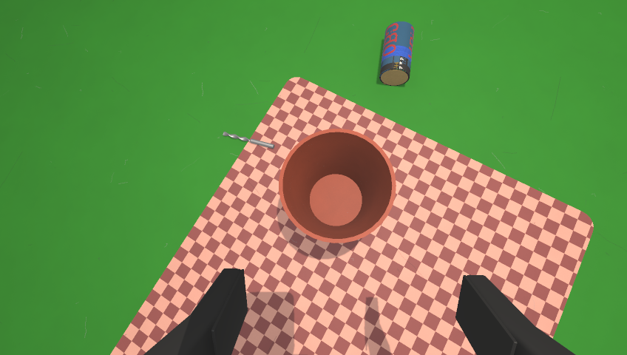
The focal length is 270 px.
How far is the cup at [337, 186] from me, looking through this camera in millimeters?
The cup at [337, 186] sits about 291 millimetres away.
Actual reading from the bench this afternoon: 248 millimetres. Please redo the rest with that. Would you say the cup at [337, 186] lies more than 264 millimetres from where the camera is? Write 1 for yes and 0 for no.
0
